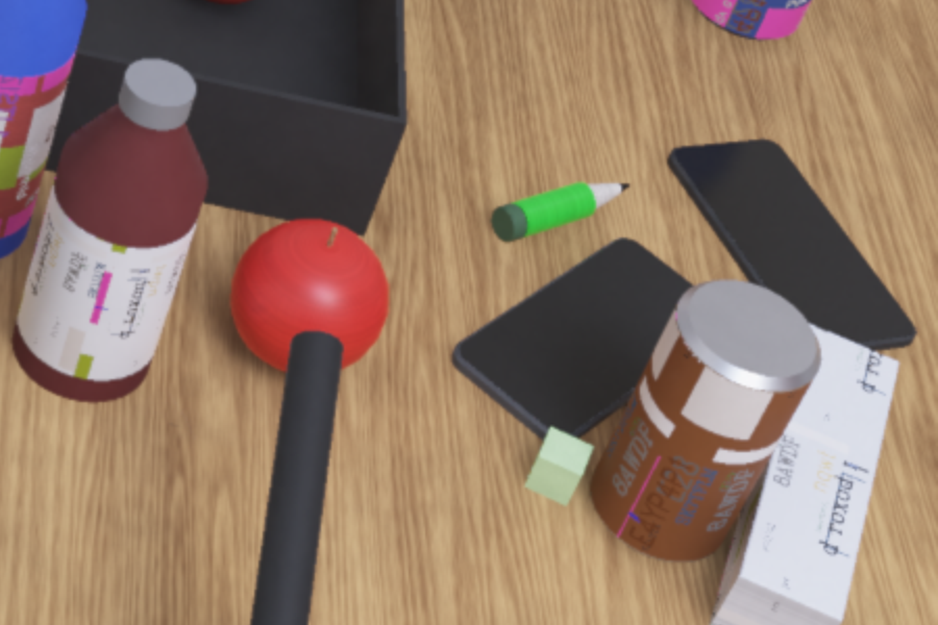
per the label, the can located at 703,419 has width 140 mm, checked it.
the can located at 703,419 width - 140 mm
